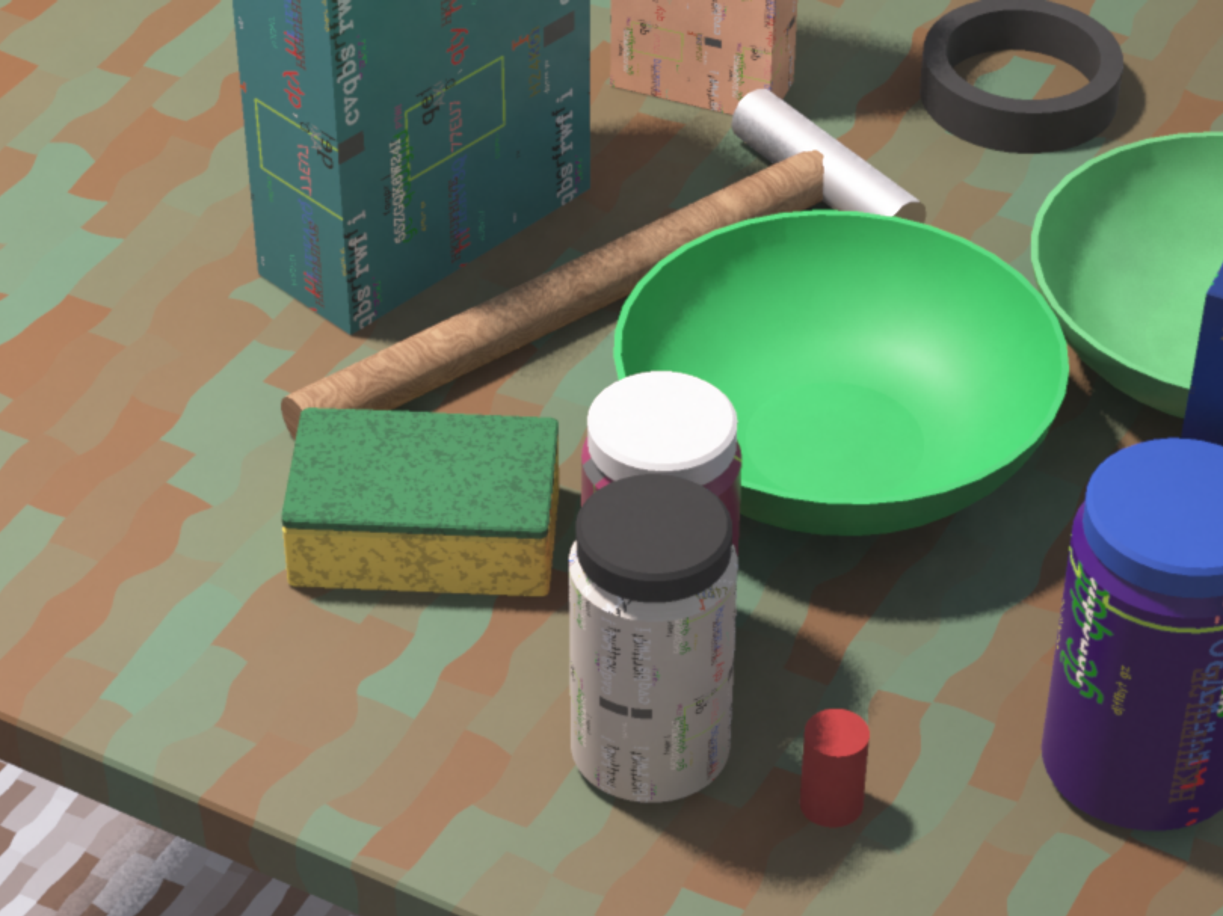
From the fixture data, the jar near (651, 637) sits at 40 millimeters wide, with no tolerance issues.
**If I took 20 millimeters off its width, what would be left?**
20 millimeters.

